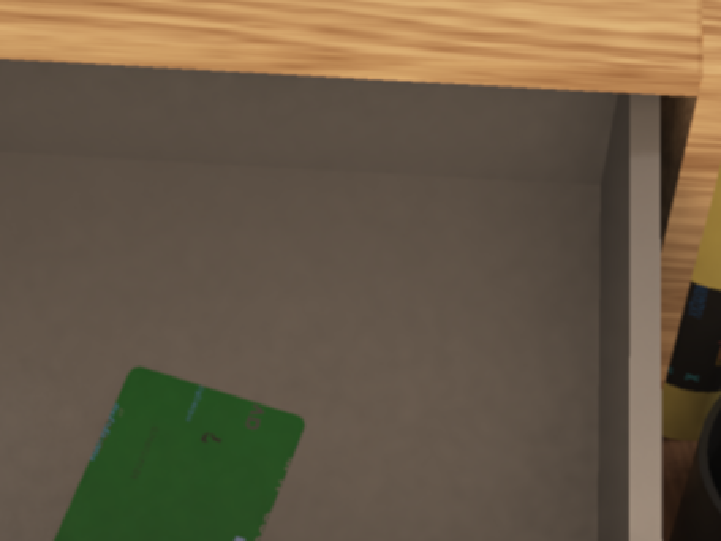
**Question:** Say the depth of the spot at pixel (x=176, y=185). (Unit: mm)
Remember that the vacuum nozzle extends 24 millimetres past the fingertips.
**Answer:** 747

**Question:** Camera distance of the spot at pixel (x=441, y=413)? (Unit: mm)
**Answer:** 708

